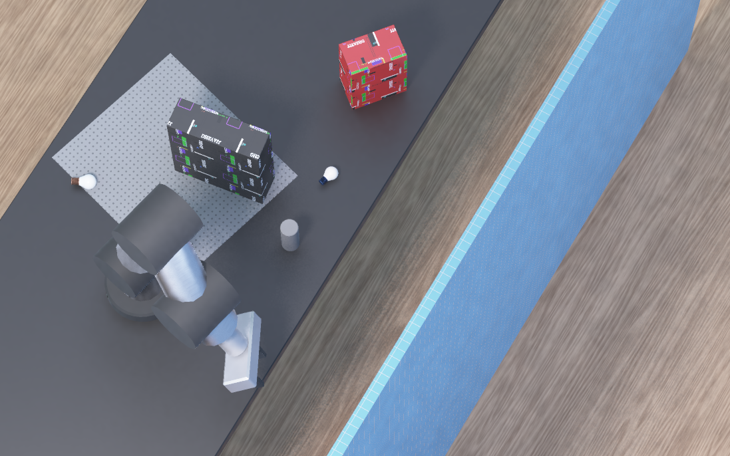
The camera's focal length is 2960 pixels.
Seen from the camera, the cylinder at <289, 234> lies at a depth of 5.09 m.
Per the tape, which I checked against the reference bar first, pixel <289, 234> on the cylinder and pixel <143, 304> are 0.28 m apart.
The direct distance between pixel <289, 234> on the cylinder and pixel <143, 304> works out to 0.28 m.
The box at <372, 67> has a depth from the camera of 5.11 m.
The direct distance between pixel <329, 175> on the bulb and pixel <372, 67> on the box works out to 0.22 m.
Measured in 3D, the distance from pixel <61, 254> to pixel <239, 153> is 0.4 m.
